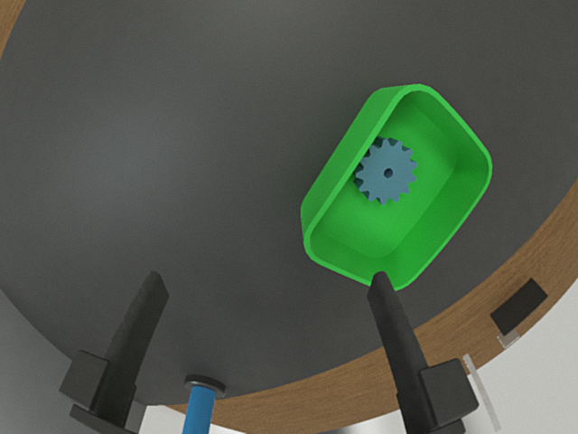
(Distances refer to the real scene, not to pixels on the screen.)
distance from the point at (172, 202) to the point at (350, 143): 0.164 m
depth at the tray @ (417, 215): 0.204 m
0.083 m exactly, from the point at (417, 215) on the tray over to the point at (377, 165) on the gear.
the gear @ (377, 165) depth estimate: 0.172 m
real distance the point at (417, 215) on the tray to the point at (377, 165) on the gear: 0.083 m
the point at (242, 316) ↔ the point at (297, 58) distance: 0.294 m
